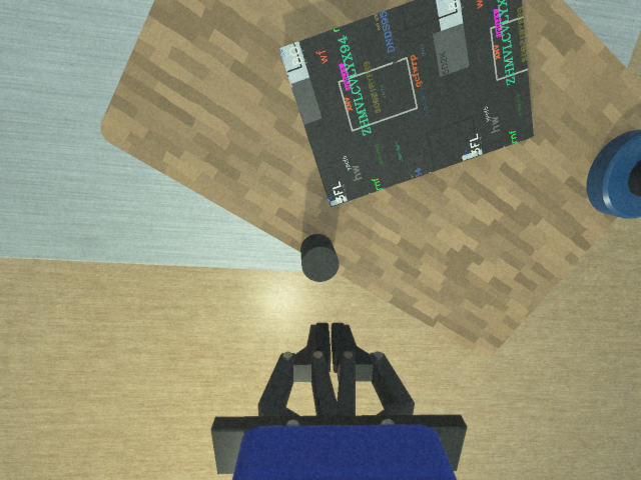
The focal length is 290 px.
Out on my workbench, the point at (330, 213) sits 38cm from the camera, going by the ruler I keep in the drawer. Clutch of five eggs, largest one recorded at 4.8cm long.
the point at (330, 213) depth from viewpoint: 38cm
